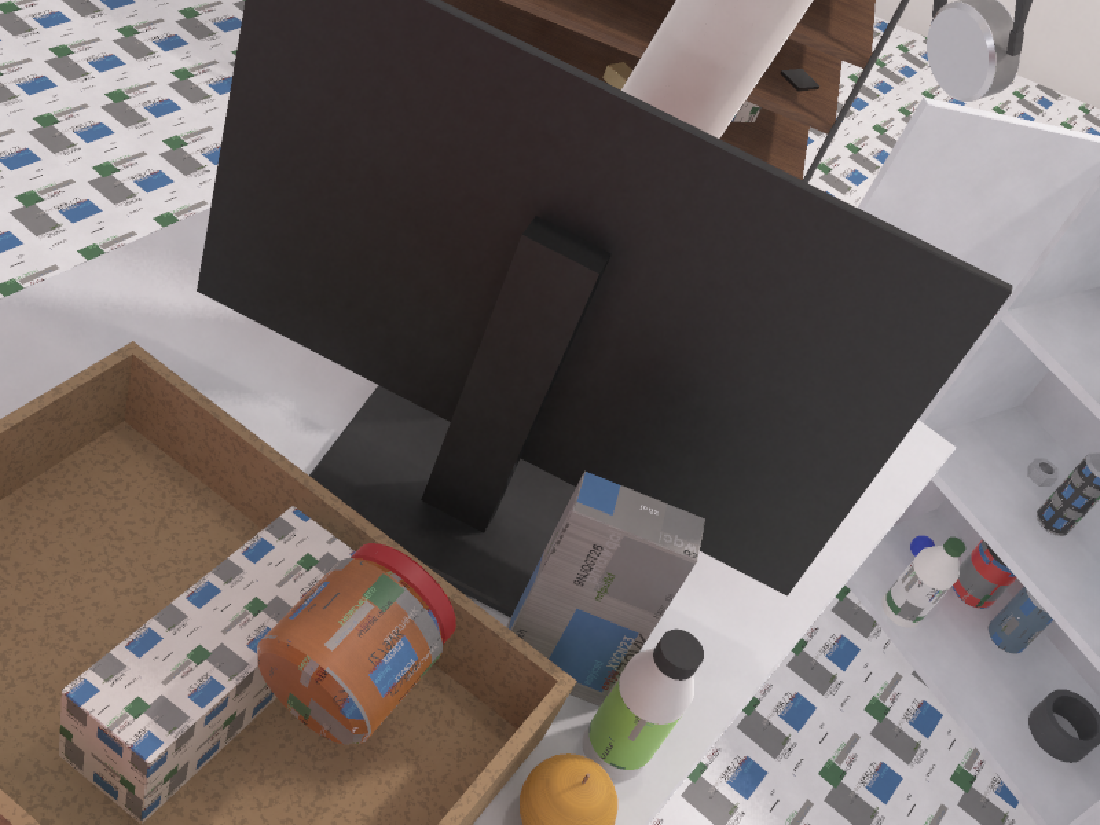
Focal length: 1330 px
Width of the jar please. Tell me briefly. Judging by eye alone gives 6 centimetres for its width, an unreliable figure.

Close to 8.4 centimetres.

